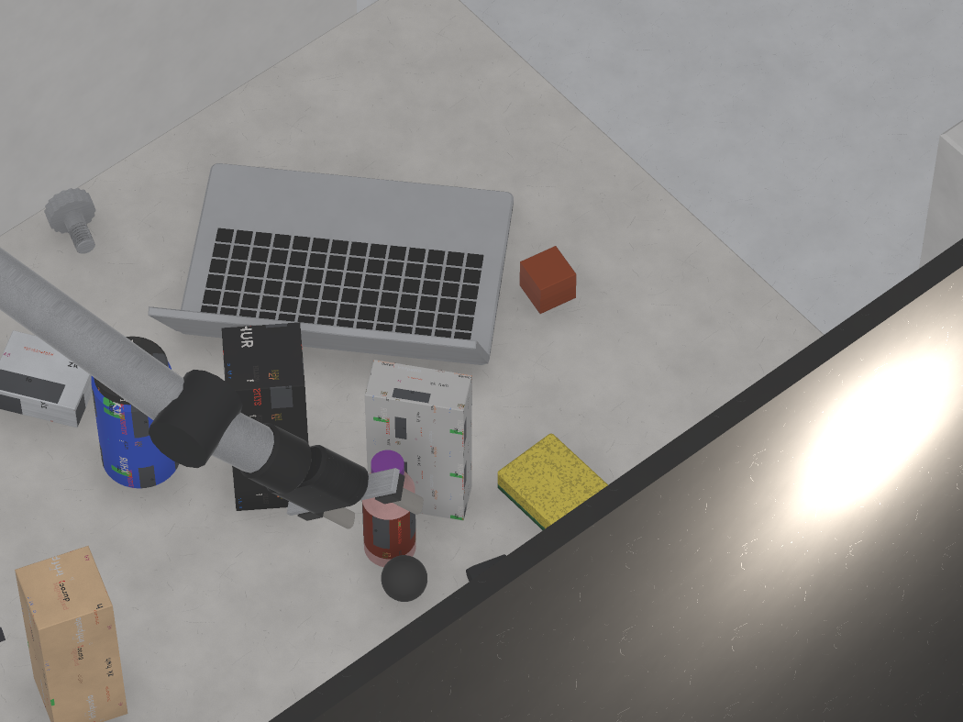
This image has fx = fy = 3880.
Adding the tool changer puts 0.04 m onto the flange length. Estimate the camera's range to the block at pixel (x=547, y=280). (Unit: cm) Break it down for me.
Actual size ≈ 5.1 cm
Endpoints: (524, 290), (571, 268)
Size in pixels = √((571 - 524)² + (290 - 268)²) = 52 px
Distance from the camera = focal length × actual size / size in pixels = 3880 × 5.1 / 52 = 380.5 cm
